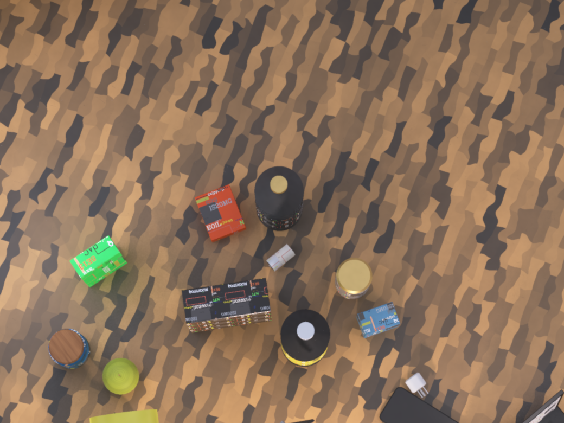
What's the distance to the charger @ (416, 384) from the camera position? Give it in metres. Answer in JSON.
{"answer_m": 3.88}

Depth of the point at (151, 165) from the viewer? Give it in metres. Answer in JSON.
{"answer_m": 3.96}

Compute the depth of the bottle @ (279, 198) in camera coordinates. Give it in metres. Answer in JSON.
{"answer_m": 3.67}

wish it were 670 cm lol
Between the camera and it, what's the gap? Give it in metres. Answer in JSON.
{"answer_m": 3.67}

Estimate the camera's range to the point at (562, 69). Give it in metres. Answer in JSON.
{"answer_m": 3.98}

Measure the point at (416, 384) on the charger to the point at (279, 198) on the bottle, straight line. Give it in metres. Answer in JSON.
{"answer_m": 0.48}

